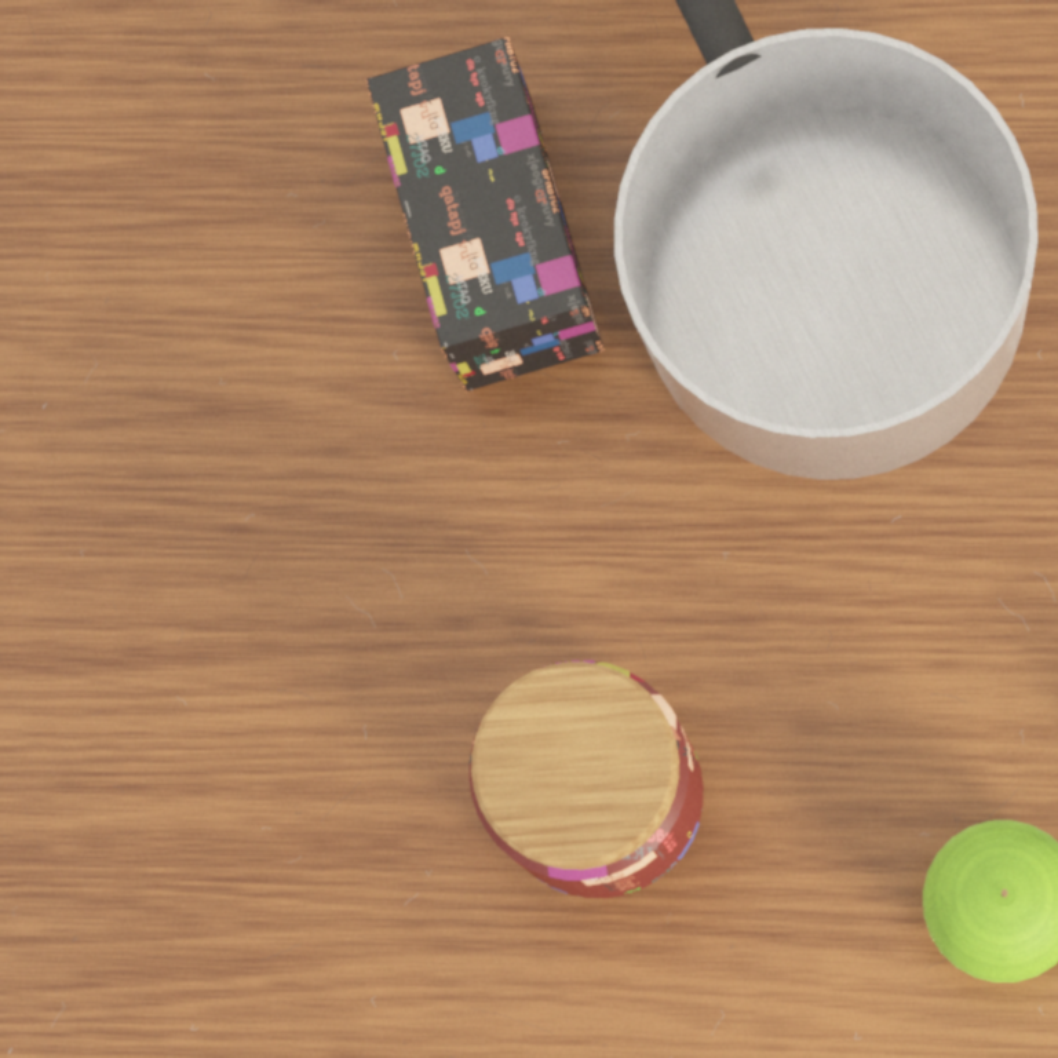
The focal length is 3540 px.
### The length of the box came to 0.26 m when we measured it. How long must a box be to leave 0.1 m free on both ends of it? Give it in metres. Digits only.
0.46

